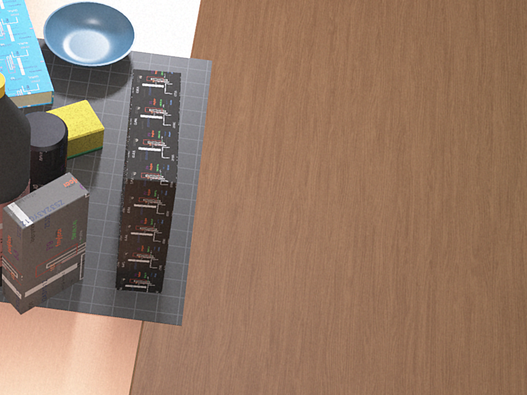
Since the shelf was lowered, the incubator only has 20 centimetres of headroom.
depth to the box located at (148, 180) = 172 centimetres
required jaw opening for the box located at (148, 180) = 6 centimetres
